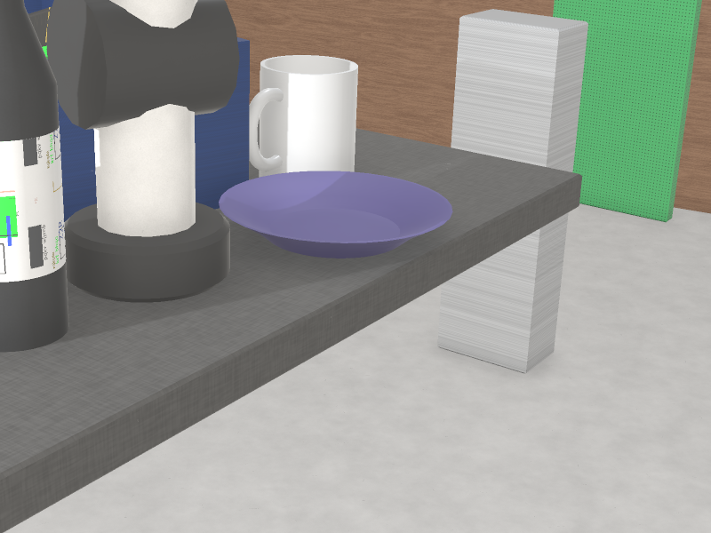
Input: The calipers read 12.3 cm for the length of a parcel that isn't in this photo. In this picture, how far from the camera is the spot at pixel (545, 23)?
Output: 213.5 cm.
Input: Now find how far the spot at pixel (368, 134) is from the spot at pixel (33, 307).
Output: 51.3 cm.
